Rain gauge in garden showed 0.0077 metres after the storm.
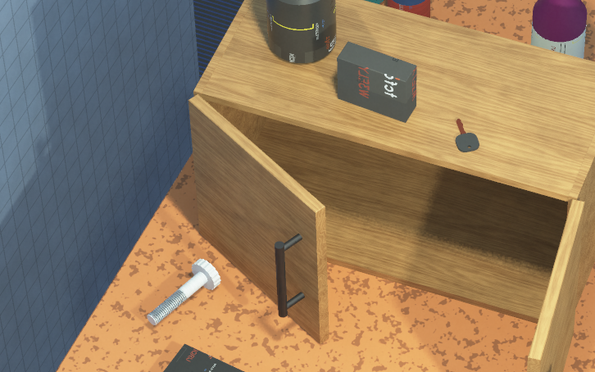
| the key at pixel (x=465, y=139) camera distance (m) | 3 |
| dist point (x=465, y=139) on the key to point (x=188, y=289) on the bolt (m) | 0.4 |
